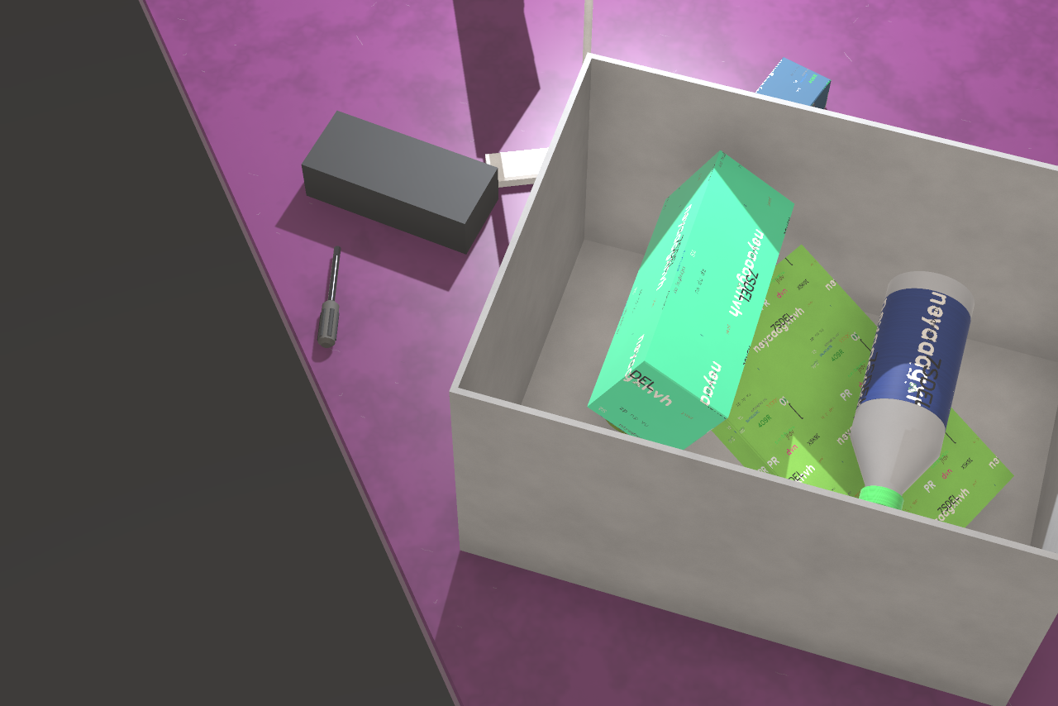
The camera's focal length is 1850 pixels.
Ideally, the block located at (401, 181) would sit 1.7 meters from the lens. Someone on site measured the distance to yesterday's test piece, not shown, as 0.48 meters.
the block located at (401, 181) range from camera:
1.5 meters.
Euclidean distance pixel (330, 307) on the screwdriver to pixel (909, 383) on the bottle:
0.5 meters.
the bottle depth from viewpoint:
1.3 meters.
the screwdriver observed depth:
1.5 meters.
